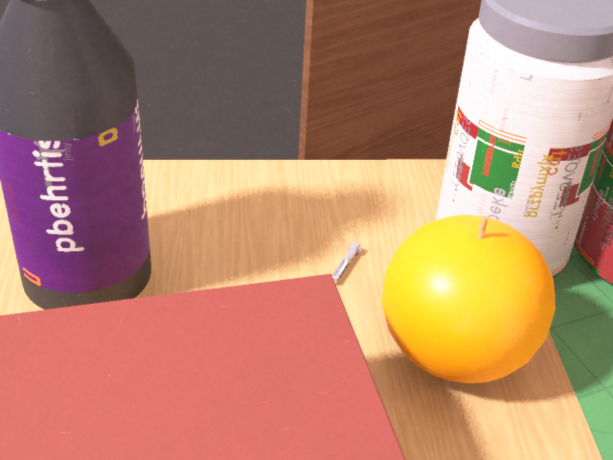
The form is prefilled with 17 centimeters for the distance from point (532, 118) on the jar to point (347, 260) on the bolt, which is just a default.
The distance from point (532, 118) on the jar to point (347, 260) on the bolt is 11.8 centimeters.
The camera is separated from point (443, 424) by 35.7 centimeters.
